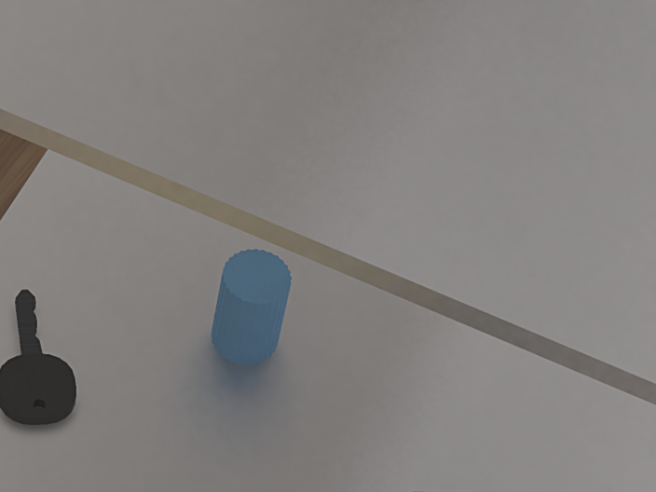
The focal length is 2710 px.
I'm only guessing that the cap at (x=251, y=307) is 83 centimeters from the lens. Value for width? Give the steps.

Distance from the camera ~ 80.5 cm
Edges: (217, 300), (283, 313)
Size in pixels = sqrt((283 - 217)**2 + (313 - 300)**2) = 67 px
Real size = distance from the camera * size in pixels / focal length = 80.5 * 67 / 2710 = 2.0 cm
